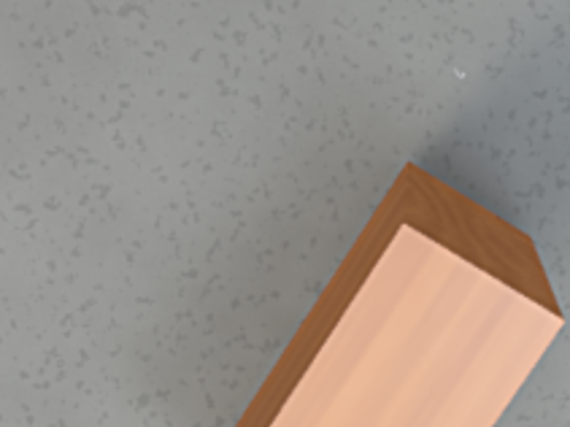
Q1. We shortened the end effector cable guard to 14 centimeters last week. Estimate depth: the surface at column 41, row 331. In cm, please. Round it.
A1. 31 centimeters.

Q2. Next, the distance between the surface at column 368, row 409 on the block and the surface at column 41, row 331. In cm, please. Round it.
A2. 12 centimeters.

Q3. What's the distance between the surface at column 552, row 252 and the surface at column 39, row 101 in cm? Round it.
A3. 16 centimeters.

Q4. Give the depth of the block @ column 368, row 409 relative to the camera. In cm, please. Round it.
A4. 22 centimeters.

